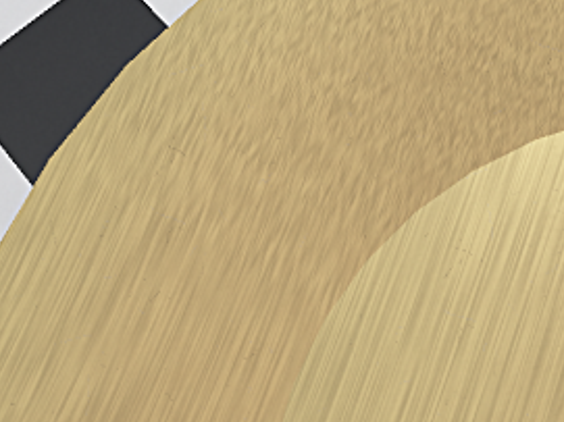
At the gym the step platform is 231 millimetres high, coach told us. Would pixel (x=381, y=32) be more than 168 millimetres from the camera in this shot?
Yep
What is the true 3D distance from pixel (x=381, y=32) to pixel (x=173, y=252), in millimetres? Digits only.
56
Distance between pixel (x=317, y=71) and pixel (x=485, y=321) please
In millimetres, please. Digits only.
55
